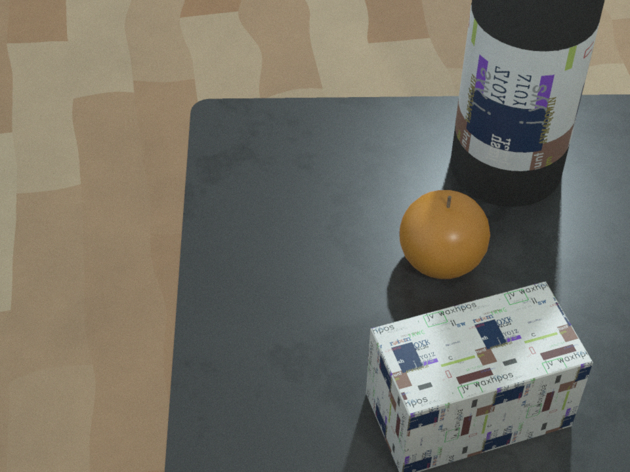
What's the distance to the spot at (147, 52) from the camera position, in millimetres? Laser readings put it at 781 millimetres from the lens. 781 millimetres.
